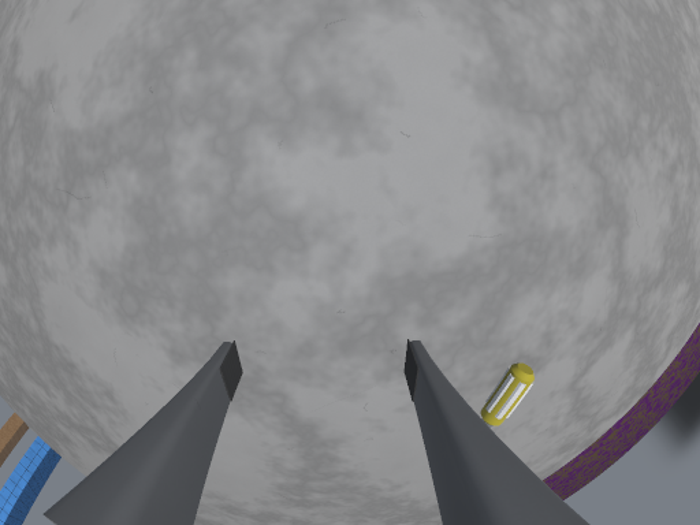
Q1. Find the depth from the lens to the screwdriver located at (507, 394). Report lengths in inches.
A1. 5.6

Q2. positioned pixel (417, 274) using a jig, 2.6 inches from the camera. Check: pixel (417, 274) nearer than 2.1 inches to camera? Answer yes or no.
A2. No

